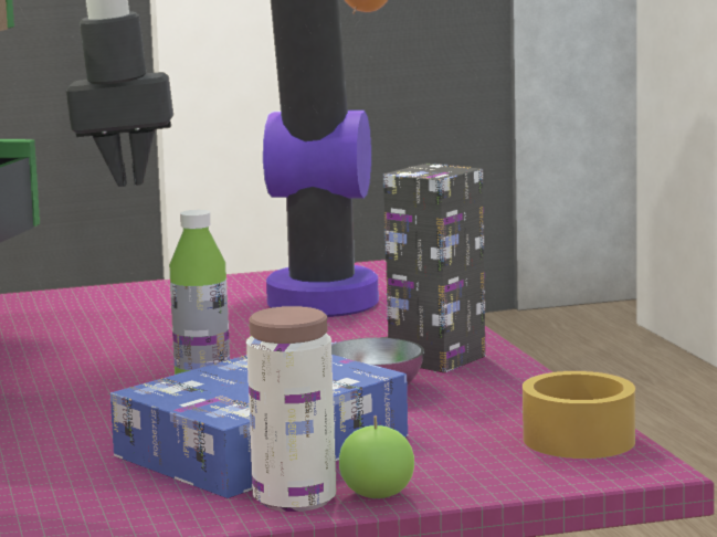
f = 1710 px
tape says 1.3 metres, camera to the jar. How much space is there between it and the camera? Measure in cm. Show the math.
Distance ~ 130.0 cm (from the question)
There's nothing to calculate: the depth is 130.0 cm.
